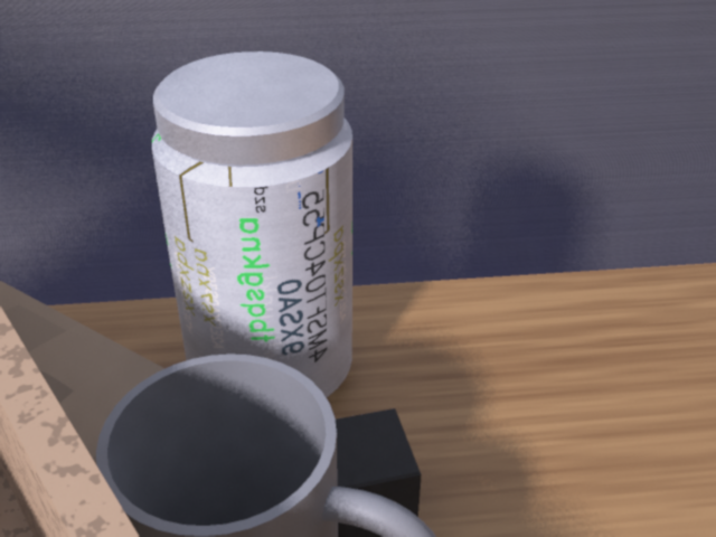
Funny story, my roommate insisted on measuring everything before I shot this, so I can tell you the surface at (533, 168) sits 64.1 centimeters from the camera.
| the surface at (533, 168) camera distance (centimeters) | 64.1 |
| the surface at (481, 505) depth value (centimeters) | 24.9 |
